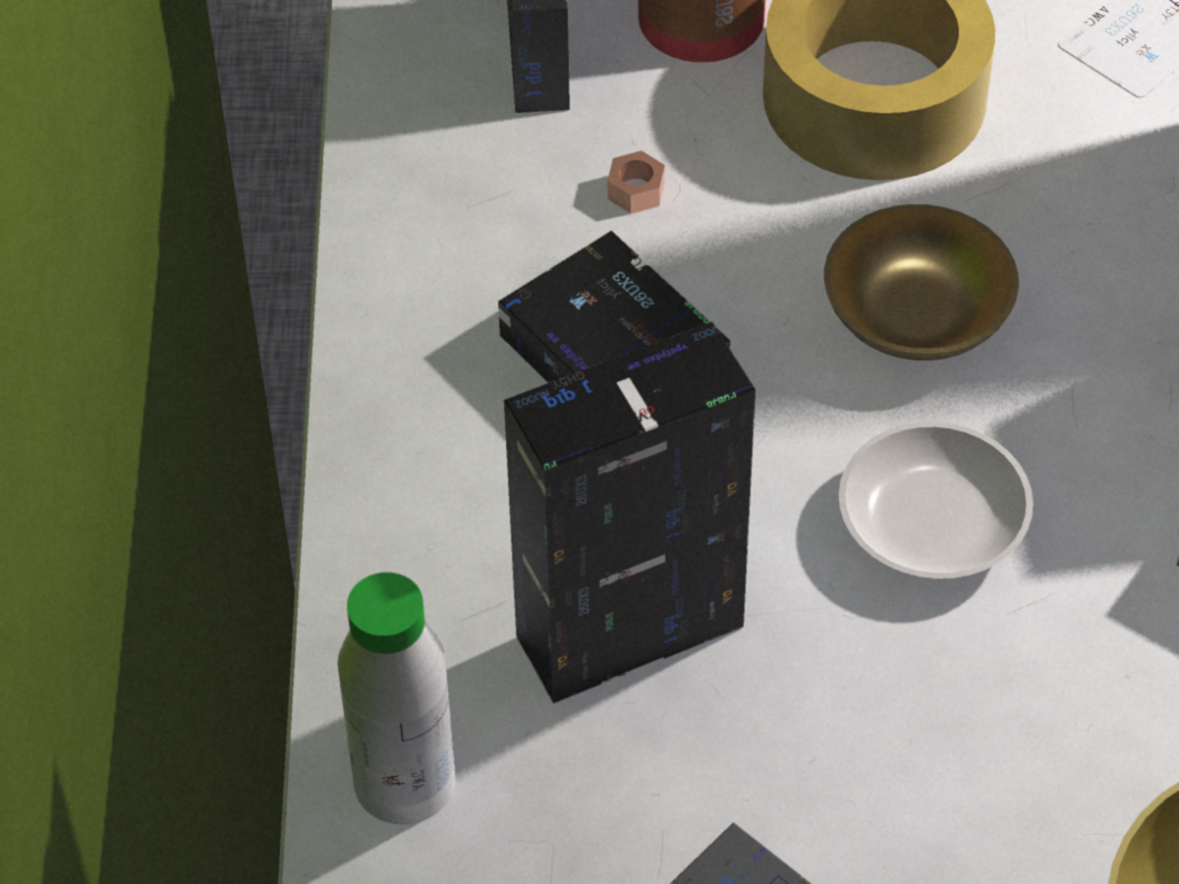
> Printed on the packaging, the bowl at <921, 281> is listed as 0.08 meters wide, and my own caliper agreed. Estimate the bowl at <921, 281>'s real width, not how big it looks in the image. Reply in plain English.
0.08 meters wide.
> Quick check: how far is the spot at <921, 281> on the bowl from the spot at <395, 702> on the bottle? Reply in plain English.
Straight line: 0.34 meters.
